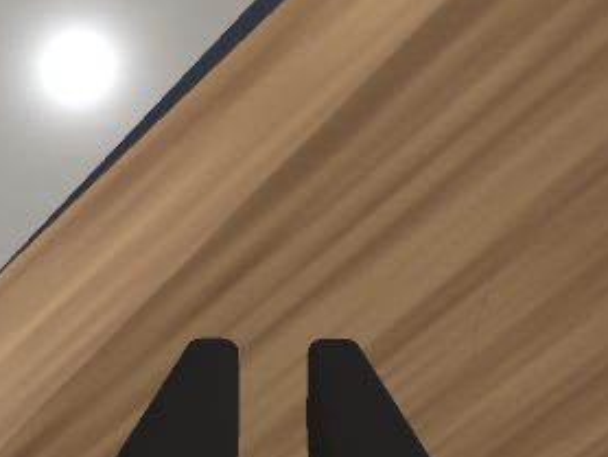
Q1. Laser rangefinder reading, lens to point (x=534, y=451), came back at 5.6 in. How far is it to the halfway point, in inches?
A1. 2.8 in.

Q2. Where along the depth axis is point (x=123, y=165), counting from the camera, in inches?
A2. 4.7 in.

